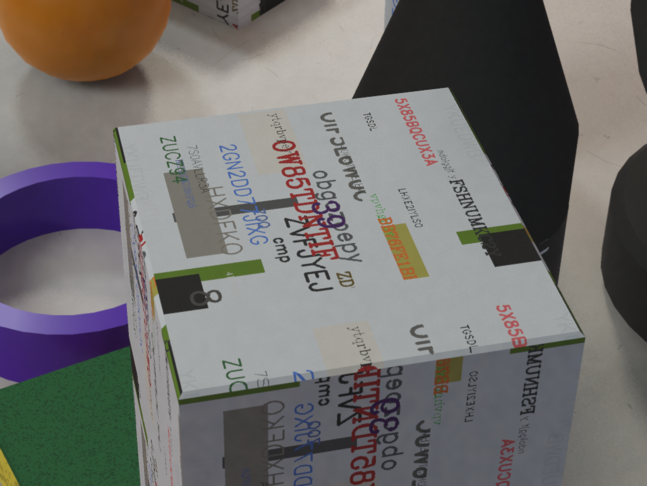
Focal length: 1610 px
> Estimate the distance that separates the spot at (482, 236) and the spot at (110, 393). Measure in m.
0.235
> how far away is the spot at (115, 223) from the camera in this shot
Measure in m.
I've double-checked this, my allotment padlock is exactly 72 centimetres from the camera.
0.598
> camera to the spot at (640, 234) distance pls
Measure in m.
0.548
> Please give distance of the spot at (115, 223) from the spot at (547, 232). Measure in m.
0.227
